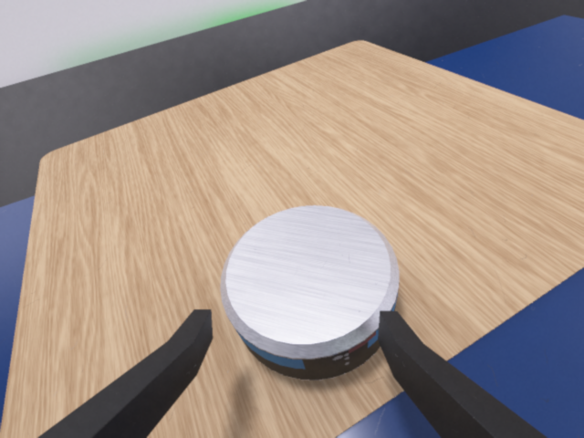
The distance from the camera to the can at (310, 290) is 139 mm.
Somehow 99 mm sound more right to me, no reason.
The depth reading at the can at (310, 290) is 139 mm.
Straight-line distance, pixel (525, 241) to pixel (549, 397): 83 mm.
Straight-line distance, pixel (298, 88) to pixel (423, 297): 275 mm.
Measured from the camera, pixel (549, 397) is 130 mm away.
